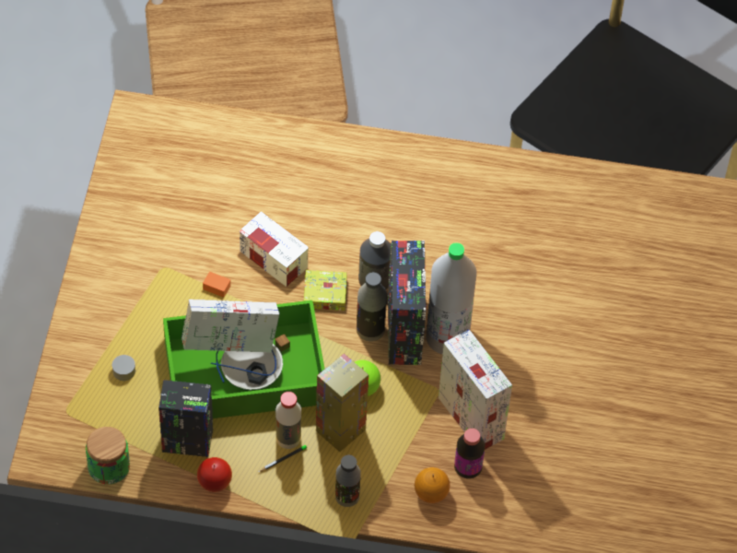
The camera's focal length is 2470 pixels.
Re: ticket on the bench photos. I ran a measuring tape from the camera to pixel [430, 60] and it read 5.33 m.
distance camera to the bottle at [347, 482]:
3.95 m
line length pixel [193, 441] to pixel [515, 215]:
0.74 m
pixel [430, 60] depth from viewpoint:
5.33 m
